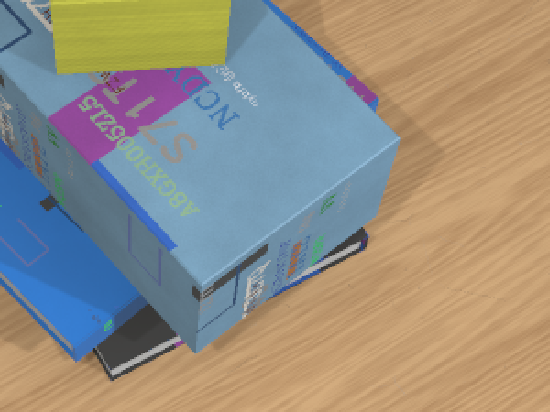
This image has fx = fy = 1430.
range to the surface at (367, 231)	71.8 cm.
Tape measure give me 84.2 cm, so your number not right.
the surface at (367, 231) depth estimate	84.2 cm.
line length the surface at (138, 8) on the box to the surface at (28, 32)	8 cm.
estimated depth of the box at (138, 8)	68.5 cm.
